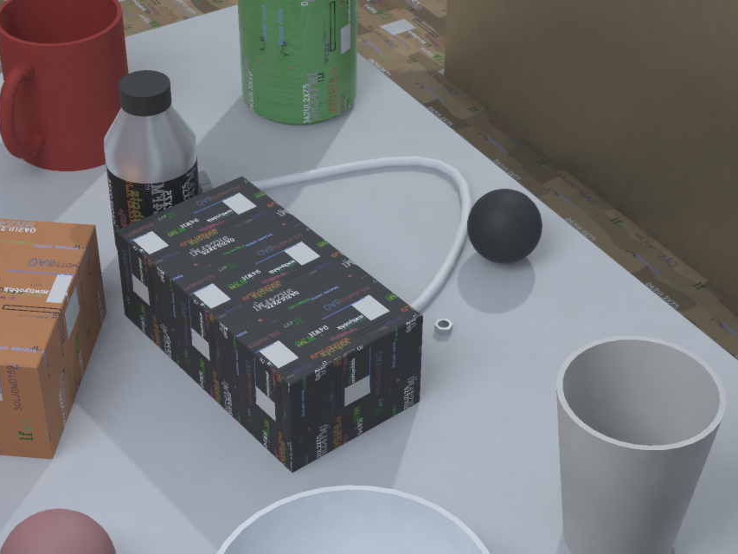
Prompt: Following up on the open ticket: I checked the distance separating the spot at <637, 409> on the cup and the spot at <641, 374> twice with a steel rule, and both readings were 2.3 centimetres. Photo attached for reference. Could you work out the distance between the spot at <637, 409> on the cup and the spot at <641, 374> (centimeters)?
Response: 2.3

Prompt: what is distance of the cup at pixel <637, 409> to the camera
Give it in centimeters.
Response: 82.4

